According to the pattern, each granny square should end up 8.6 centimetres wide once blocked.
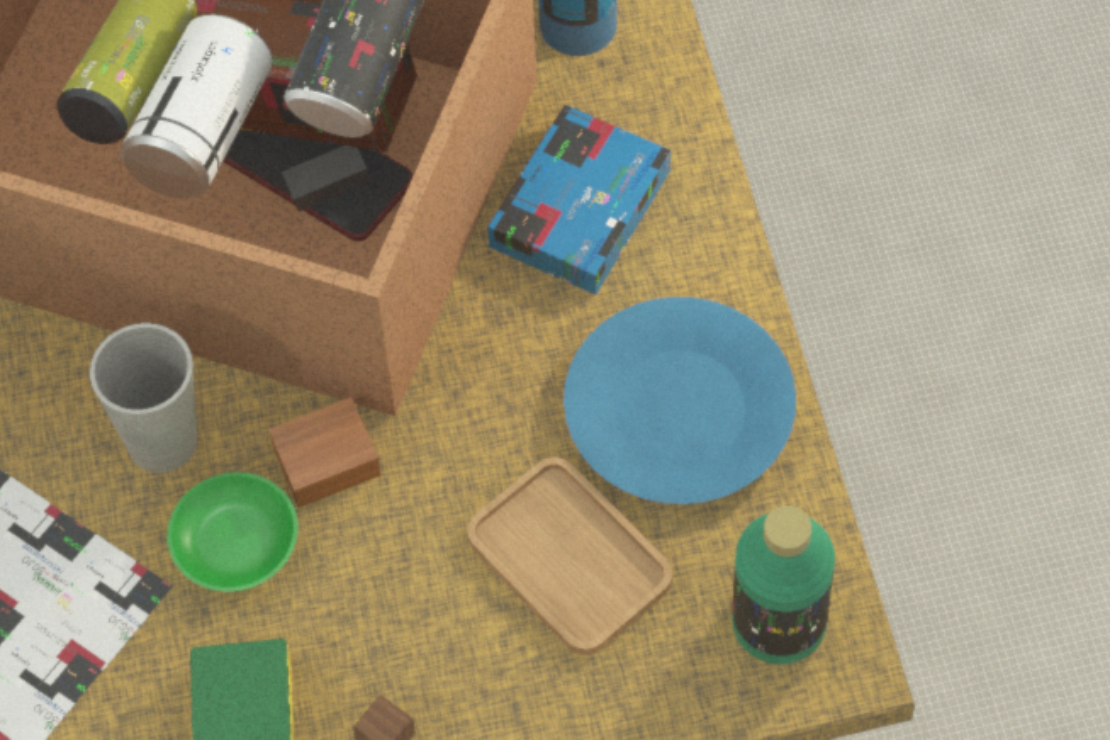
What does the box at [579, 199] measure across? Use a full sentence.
The width across the box at [579, 199] works out to 9 centimetres.
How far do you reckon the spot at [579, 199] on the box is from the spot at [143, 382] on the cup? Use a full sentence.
In the real scene, the spot at [579, 199] on the box and the spot at [143, 382] on the cup are separated by 34 centimetres, point to point.
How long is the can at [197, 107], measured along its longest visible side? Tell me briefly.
Along its longest axis, the can at [197, 107] measures 13 centimetres.
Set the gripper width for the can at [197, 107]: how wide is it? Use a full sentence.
The width across the can at [197, 107] works out to 6 centimetres.
